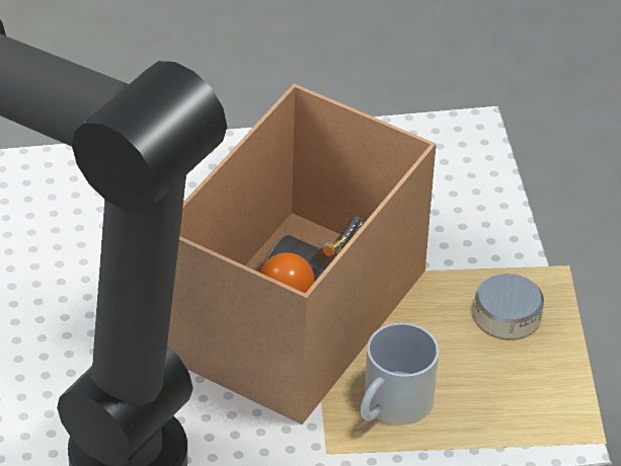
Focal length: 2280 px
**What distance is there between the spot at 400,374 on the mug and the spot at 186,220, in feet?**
Roughly 1 ft.

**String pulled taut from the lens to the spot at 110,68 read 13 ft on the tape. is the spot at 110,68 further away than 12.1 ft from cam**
Yes.

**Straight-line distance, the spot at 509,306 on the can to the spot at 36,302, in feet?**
Roughly 1.8 ft.

